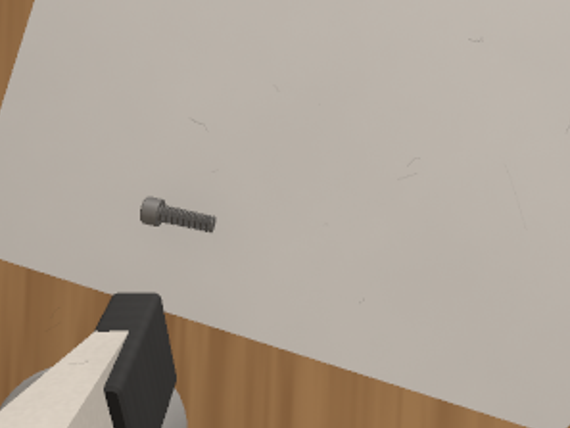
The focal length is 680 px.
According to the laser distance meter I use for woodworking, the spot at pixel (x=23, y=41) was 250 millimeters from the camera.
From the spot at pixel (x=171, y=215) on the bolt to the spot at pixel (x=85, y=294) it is 43 millimeters.
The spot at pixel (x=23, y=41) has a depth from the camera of 250 millimeters.
